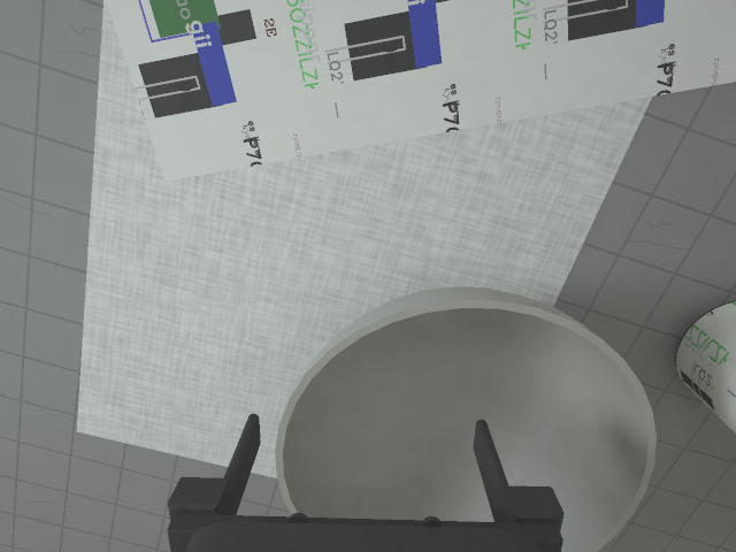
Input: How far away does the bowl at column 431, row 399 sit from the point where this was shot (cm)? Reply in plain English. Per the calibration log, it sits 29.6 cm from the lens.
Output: It's 29.6 cm, as stated.
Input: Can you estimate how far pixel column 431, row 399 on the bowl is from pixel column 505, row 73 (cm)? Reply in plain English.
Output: 18.9 cm
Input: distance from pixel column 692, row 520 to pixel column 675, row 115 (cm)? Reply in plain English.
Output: Straight line: 28 cm.
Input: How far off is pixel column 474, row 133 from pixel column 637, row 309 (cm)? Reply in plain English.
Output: 14.2 cm
